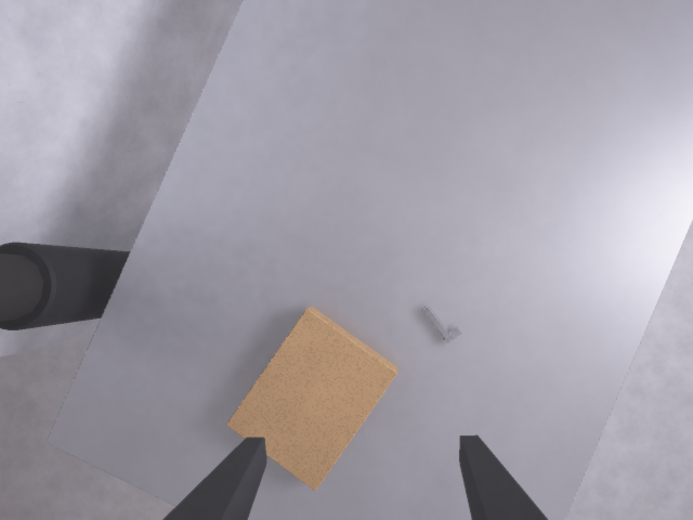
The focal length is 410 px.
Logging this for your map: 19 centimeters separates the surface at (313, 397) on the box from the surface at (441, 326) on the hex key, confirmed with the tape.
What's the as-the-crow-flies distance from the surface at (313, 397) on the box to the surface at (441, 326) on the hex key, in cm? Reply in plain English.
The 3D distance between the surface at (313, 397) on the box and the surface at (441, 326) on the hex key comes to 19 centimeters.
